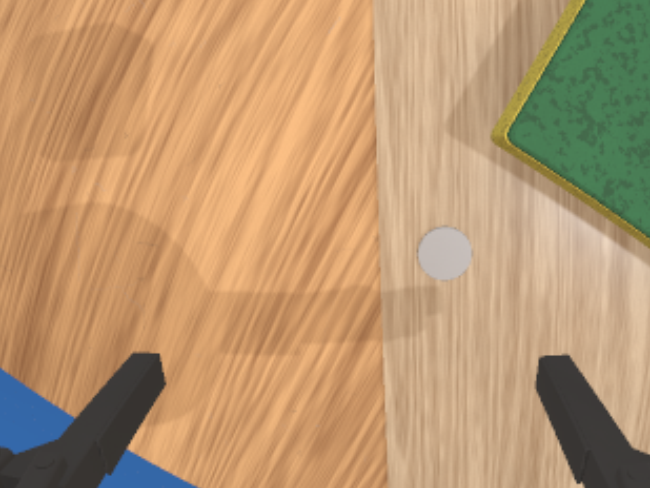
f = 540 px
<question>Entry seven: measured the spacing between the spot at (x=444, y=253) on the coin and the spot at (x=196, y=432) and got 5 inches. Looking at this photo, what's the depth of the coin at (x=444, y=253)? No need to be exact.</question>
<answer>In camera coordinates, the coin at (x=444, y=253) has a depth of 7 inches.</answer>
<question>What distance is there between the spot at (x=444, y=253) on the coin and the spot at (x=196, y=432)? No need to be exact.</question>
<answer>The direct distance between the spot at (x=444, y=253) on the coin and the spot at (x=196, y=432) works out to 5 inches.</answer>
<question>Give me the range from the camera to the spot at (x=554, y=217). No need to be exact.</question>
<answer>Measured from the camera, the spot at (x=554, y=217) is 7 inches away.</answer>
